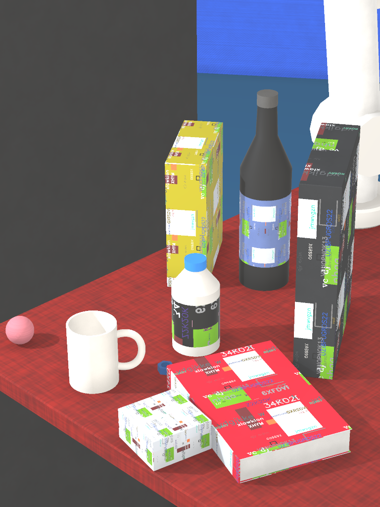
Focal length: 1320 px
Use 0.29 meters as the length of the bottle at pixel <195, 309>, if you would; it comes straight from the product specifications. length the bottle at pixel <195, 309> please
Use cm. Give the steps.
Real size: about 29.0 cm (your figure)
Answer: 29.0 cm
